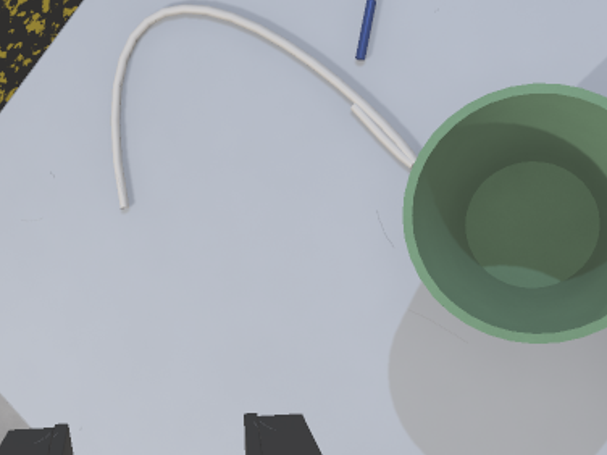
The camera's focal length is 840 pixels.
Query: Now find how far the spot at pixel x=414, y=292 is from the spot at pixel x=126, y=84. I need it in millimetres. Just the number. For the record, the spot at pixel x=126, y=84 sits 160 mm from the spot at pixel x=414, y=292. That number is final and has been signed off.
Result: 160
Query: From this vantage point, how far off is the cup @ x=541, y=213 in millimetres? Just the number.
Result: 332
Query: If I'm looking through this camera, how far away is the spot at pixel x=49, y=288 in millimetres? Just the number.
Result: 387
